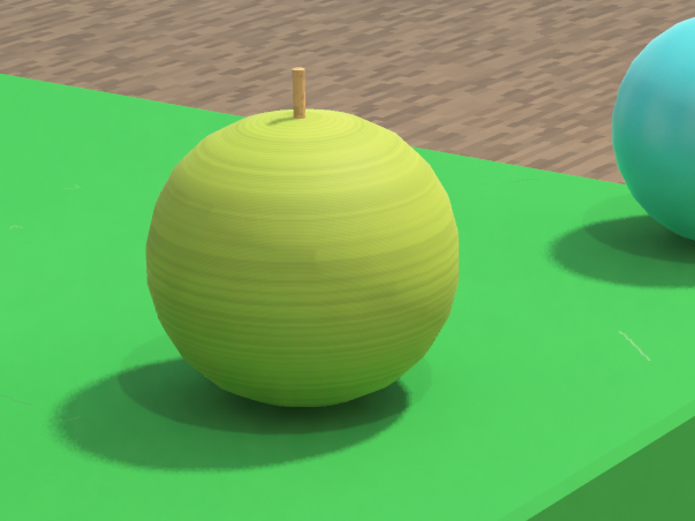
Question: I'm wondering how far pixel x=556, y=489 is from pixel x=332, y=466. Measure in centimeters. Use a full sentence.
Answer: The 3D distance between pixel x=332, y=466 and pixel x=556, y=489 comes to 4.4cm.

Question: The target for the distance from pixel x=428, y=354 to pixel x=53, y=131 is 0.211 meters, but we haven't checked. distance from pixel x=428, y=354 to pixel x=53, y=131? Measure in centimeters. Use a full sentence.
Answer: Between pixel x=428, y=354 and pixel x=53, y=131, the distance is 21.6cm.

